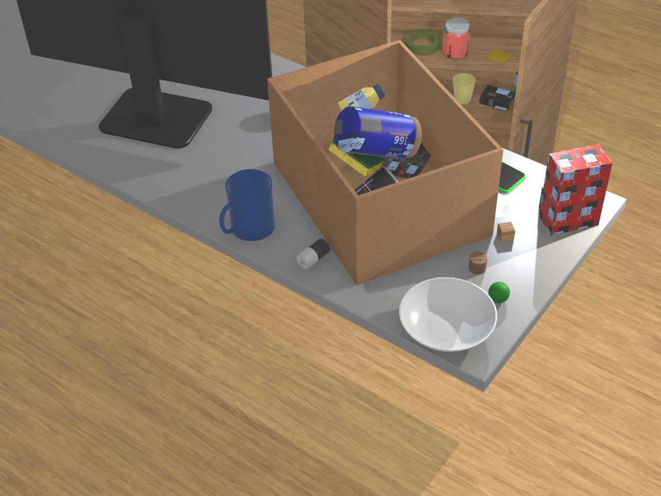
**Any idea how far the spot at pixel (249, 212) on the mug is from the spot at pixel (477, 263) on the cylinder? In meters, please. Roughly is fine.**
0.4 meters.

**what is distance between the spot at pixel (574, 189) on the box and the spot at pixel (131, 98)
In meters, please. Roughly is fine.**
1 meter.

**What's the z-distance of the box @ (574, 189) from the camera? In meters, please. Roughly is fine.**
2 meters.

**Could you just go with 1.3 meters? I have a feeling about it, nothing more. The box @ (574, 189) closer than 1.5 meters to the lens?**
Nope.

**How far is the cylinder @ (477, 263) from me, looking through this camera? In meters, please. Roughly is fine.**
1.9 meters.

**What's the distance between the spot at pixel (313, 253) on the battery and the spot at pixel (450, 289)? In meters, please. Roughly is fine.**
0.3 meters.

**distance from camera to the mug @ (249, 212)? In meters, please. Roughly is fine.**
2 meters.

